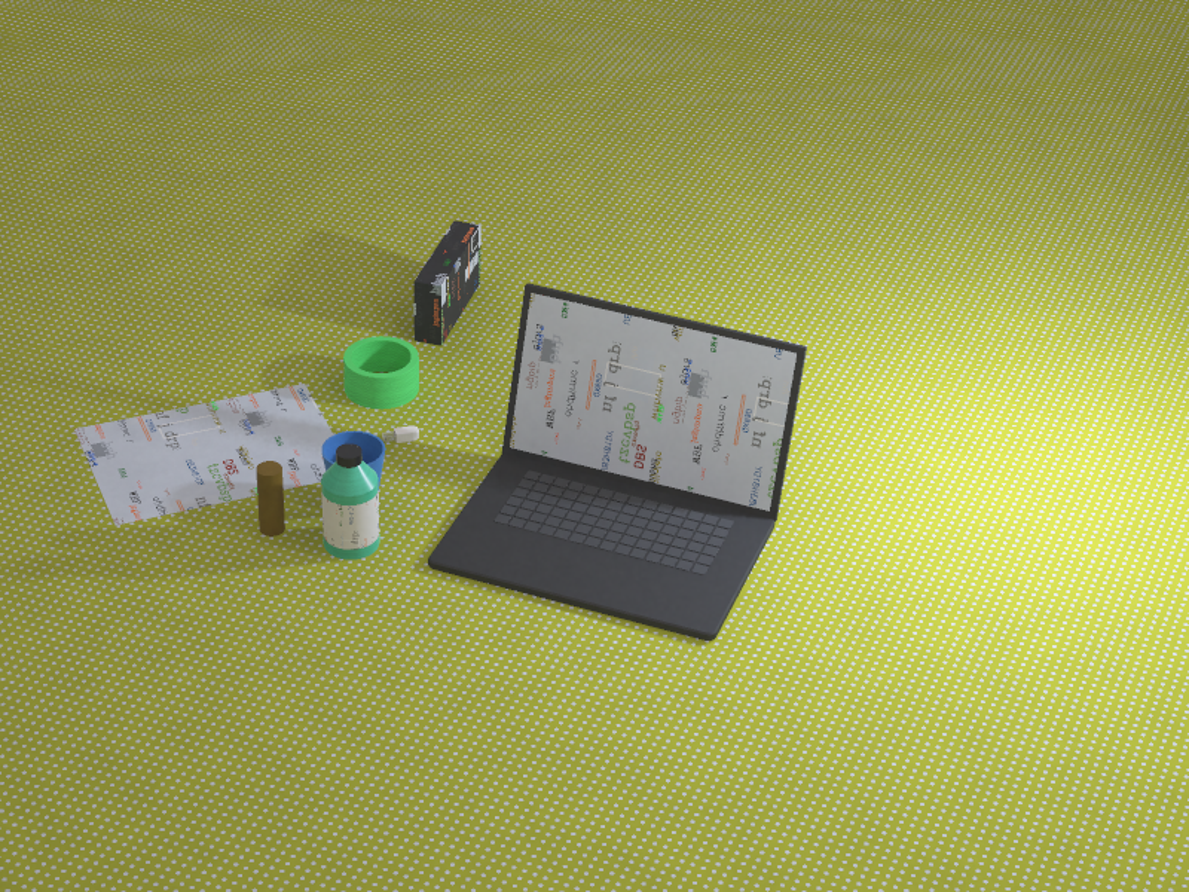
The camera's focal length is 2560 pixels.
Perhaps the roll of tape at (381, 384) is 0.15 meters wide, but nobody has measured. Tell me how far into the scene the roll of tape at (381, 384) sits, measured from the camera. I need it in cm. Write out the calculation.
True span ~ 9.3 cm
Opposite edges: (344, 372), (418, 372)
Span in pixels = 418 - 344 = 74 px
Depth = focal length * true span / span in pixels = 2560 * 9.3 / 74 = 321.7 cm
